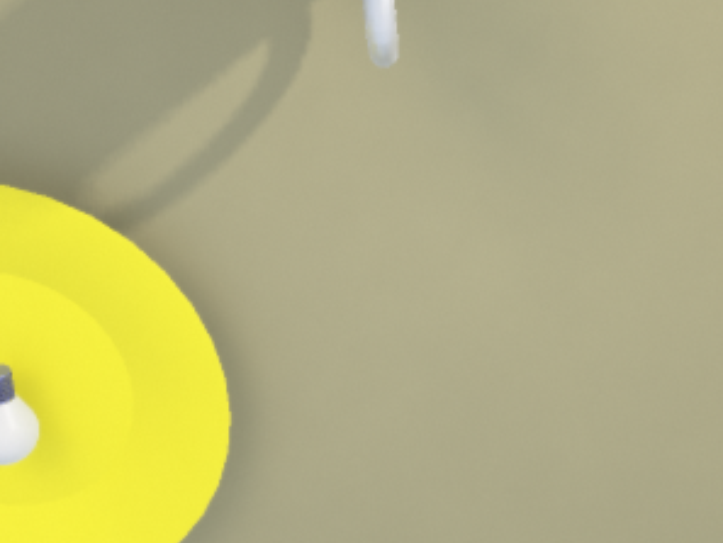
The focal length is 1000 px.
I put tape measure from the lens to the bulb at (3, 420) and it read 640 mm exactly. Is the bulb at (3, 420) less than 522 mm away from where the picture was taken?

No.

